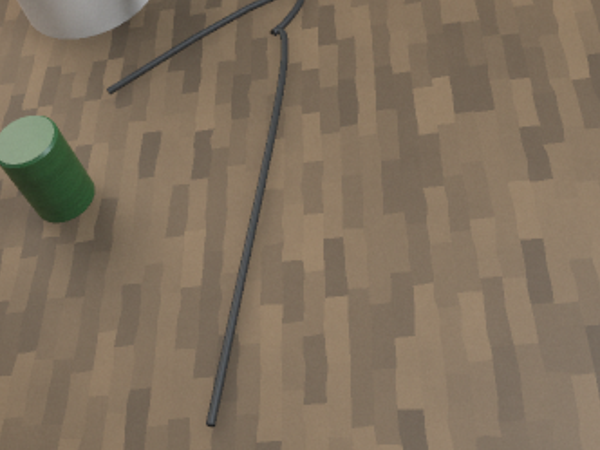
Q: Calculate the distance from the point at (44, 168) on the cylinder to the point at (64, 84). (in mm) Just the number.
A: 109
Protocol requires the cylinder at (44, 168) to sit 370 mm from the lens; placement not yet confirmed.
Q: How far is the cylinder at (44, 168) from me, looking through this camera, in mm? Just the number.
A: 381
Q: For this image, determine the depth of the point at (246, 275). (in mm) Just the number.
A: 374
